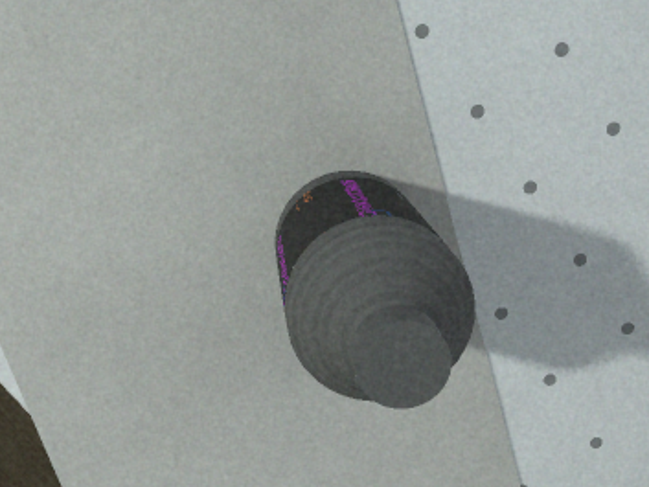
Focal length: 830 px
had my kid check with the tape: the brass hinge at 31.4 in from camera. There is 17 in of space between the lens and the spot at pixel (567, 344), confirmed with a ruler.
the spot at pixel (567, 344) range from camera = 17 in
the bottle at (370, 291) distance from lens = 11.2 in
